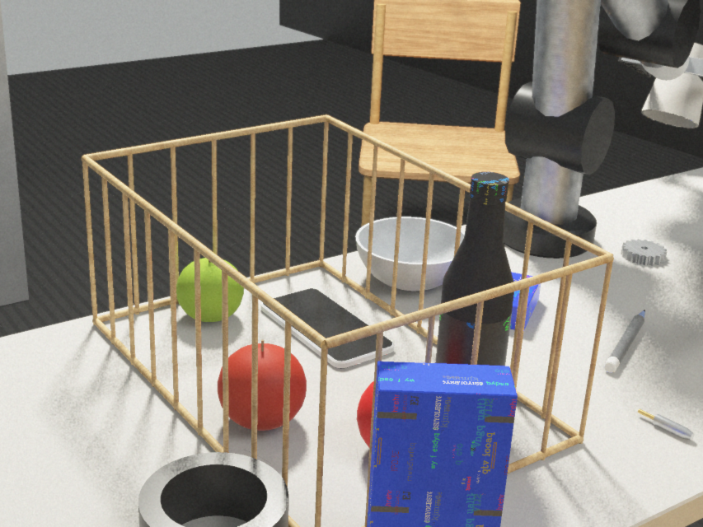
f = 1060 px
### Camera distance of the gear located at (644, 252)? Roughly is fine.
~1.27 m

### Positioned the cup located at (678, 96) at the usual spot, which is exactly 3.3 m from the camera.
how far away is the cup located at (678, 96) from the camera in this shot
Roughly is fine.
3.3 m

